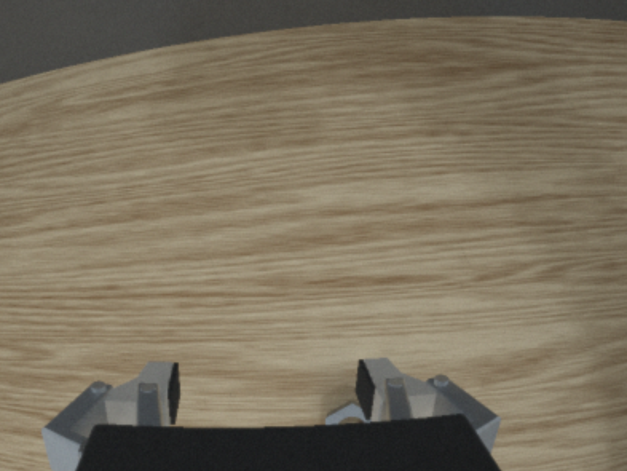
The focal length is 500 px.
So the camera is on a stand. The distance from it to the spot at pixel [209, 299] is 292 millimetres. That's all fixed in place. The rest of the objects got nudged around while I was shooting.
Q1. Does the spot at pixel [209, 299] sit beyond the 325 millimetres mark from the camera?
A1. No

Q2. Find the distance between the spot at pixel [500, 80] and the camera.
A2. Roughly 302 millimetres

